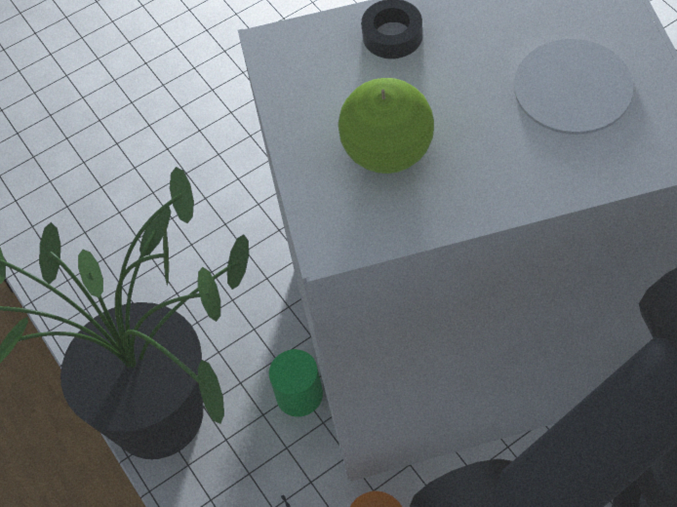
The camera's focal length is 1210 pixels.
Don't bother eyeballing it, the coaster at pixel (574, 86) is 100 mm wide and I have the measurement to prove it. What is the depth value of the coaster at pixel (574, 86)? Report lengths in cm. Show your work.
Real span = 10.0 cm (given)
Opposite edges: (514, 86), (632, 86)
Apparent span = 632 - 514 = 118 px
Distance from the camera = focal length * real span / apparent span = 1210 * 10.0 / 118 = 102.5 cm
